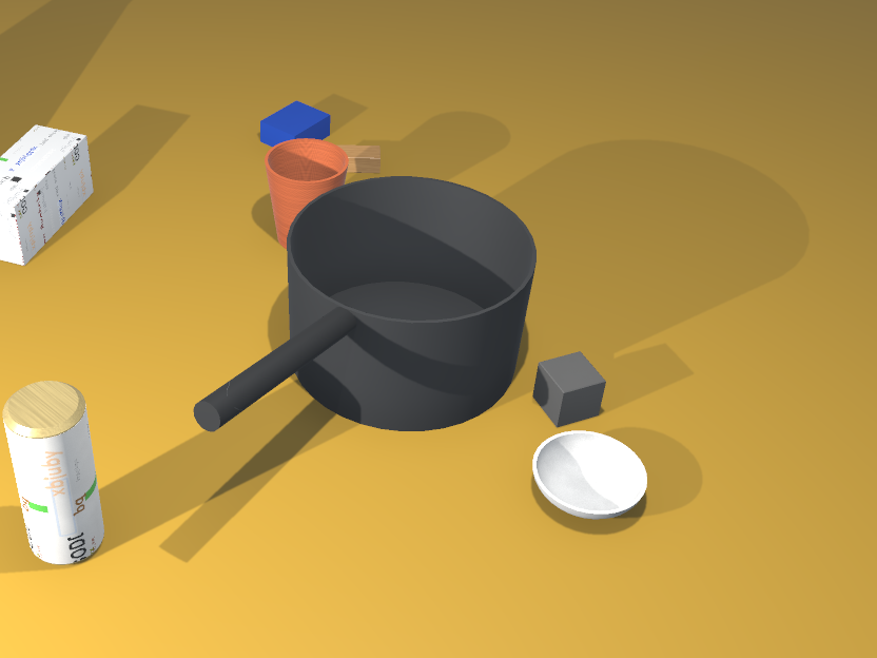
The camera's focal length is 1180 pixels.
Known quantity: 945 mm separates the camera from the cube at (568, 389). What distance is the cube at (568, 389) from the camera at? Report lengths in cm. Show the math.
Distance = 94.5 cm (your figure)
So the depth is 94.5 cm.
